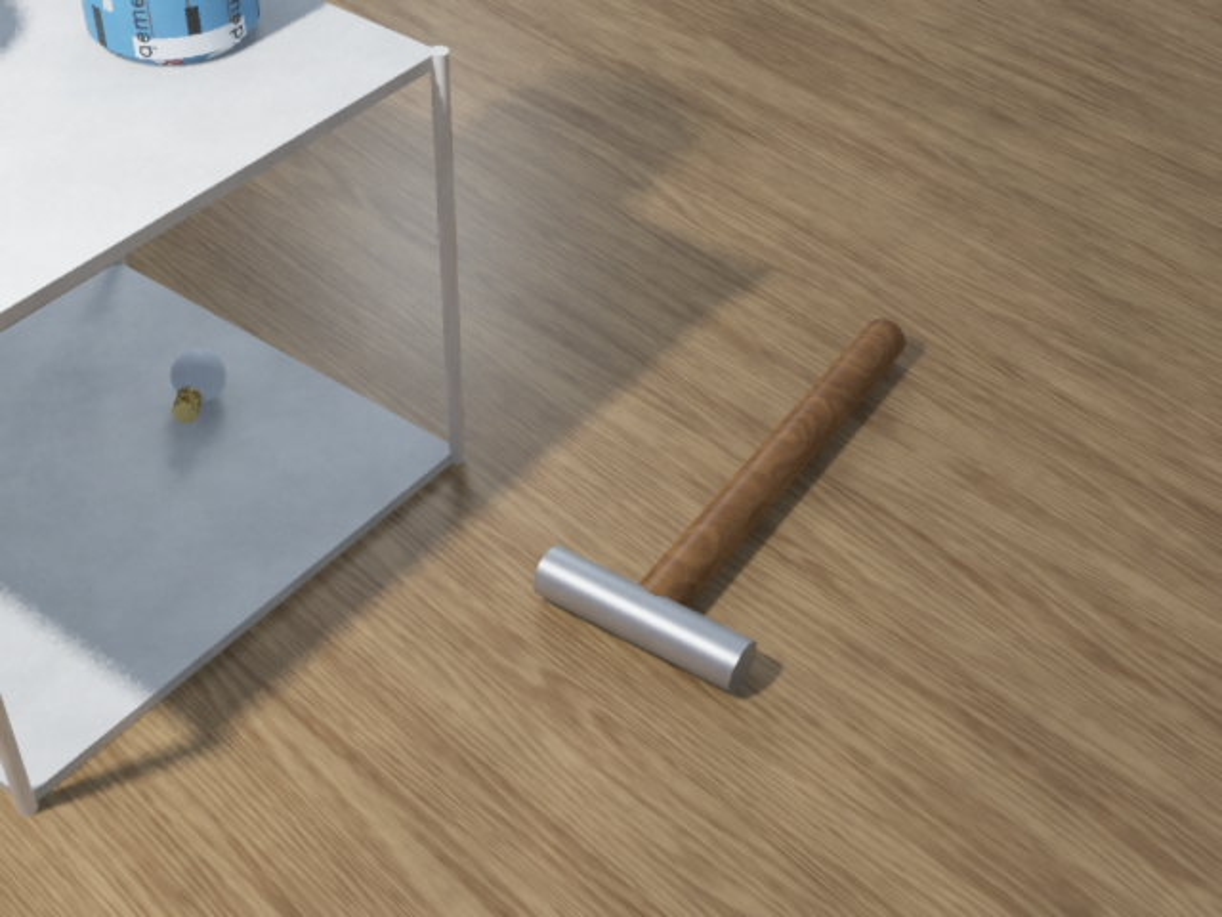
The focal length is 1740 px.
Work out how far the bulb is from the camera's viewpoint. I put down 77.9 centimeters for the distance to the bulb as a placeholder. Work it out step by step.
Physical size ≈ 2.7 cm
Opposite edges: (172, 384), (224, 384)
Size in the image = 224 - 172 = 52 px
Distance from the camera = focal length × physical size / size in the image = 1740 × 2.7 / 52 = 90.3 cm
